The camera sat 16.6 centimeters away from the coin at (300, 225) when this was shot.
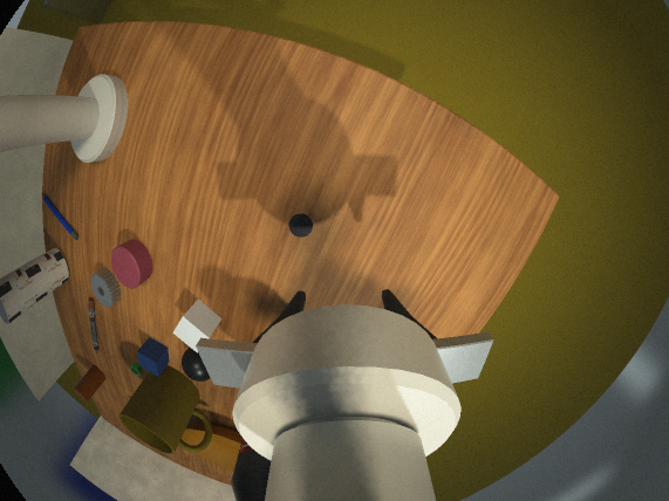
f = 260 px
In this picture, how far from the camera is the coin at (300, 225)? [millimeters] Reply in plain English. No need to estimate: it's 166 millimetres.
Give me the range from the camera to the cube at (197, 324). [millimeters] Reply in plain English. It's 174 millimetres away.
